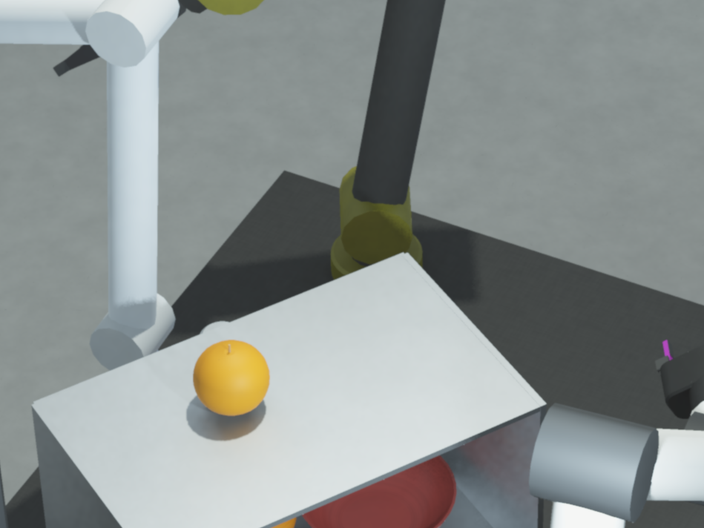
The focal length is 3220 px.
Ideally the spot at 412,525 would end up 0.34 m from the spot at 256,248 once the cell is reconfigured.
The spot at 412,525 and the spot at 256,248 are 0.54 m apart.
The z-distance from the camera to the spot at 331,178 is 5.38 m.
